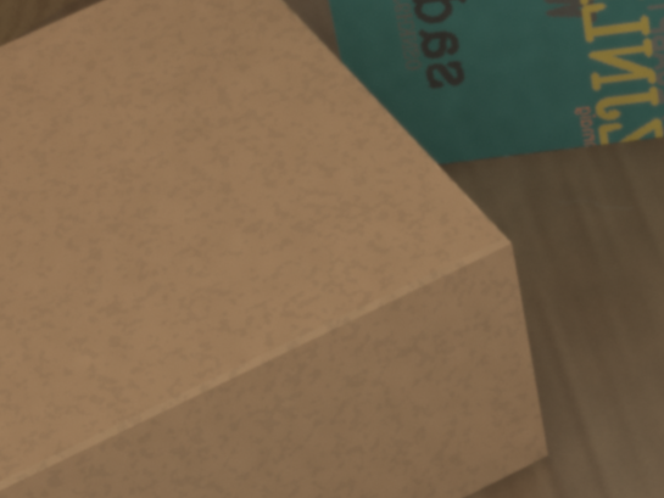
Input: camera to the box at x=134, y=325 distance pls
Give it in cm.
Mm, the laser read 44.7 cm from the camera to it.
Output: 44.7
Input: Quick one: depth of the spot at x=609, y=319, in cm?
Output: 49.6
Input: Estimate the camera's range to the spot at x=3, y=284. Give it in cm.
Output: 45.8
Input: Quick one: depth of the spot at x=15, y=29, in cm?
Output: 57.3
